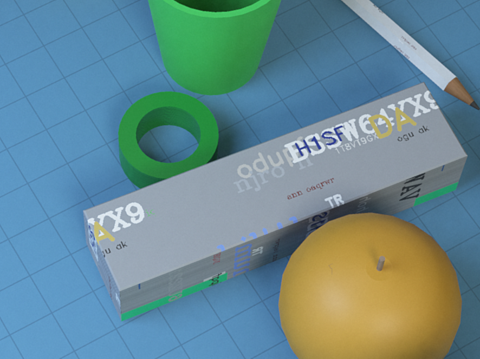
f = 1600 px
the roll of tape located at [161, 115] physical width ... 5 centimeters
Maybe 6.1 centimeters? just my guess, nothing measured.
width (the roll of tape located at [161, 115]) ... 5 centimeters
